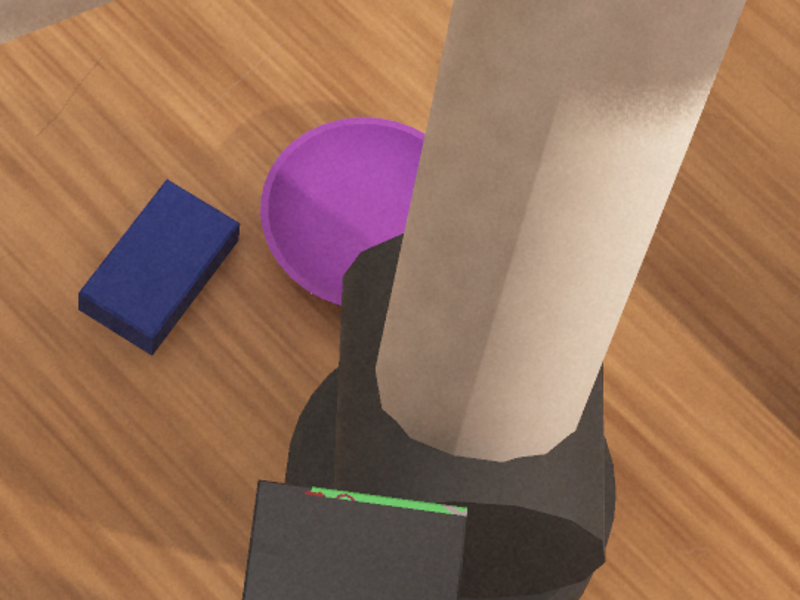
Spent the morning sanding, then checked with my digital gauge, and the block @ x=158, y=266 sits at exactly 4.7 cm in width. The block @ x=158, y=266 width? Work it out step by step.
Real size = 4.7 cm (from the question)
So the width is 4.7 cm.
